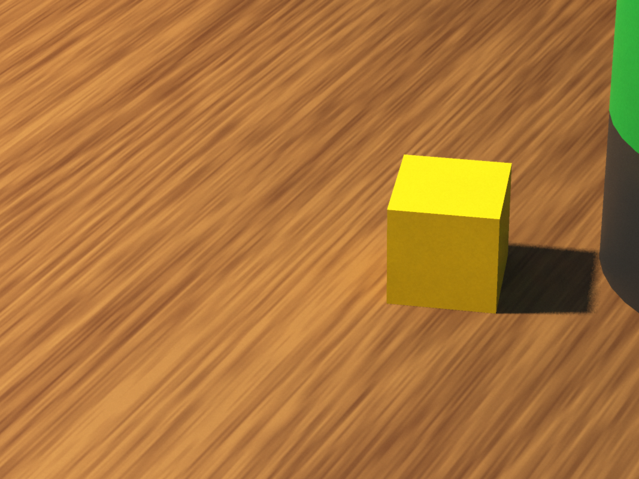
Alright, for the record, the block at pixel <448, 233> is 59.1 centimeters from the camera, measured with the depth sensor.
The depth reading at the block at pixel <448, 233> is 59.1 centimeters.
